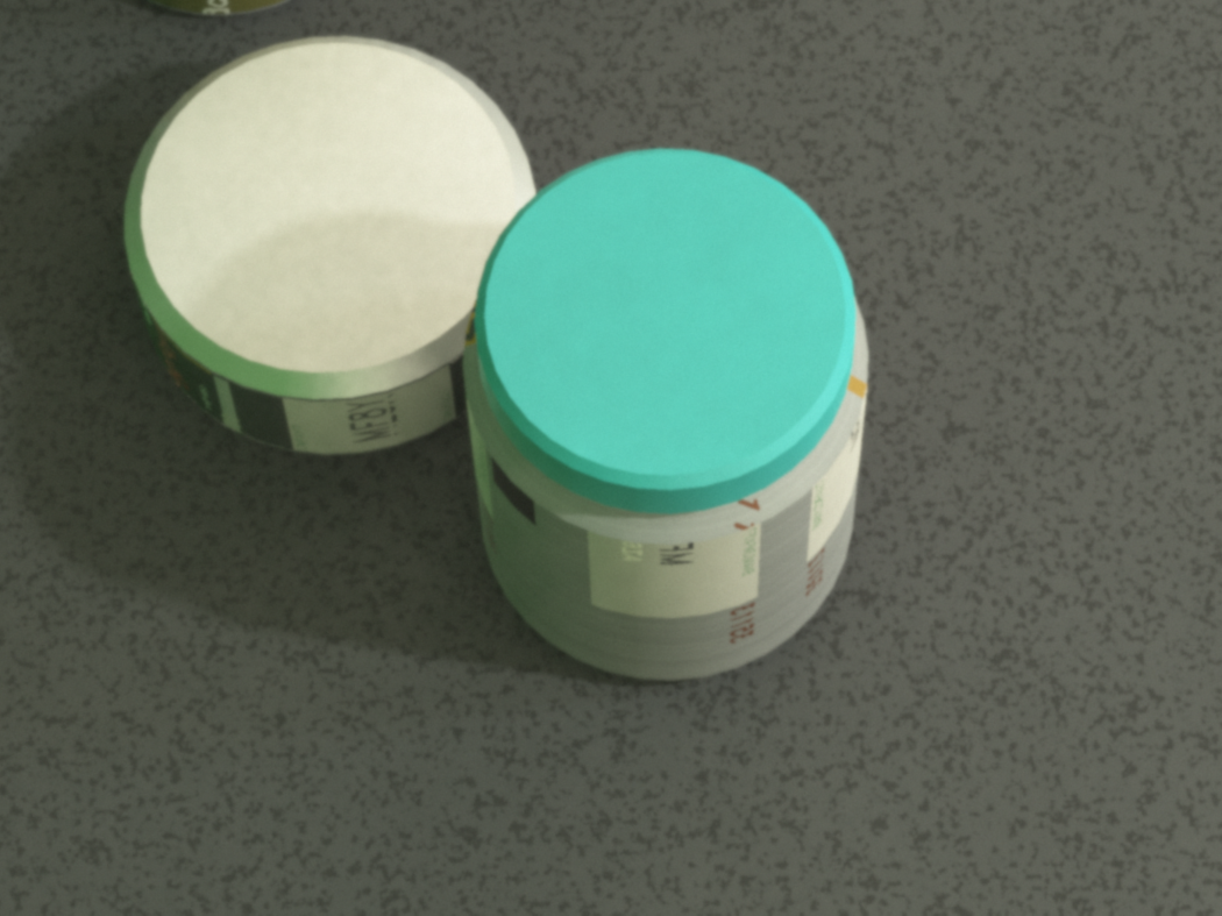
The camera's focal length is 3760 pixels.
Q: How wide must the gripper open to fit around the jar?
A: 0.074 metres.
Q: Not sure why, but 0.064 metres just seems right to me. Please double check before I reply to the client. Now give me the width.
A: 0.074 metres.
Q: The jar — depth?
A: 0.688 metres.
